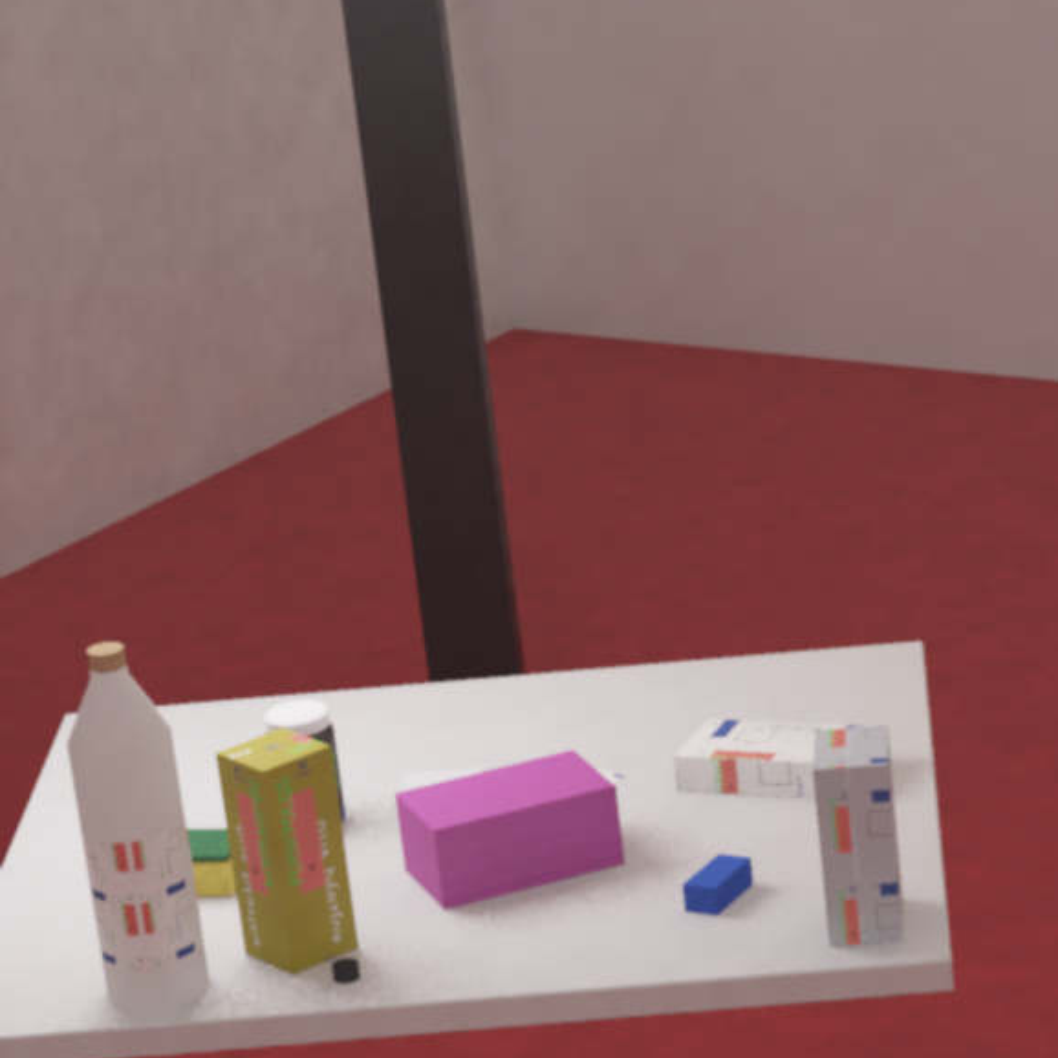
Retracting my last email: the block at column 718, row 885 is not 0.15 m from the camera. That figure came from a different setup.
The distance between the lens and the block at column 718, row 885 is 3.74 m.
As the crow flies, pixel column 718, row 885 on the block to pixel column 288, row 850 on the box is 0.37 m.
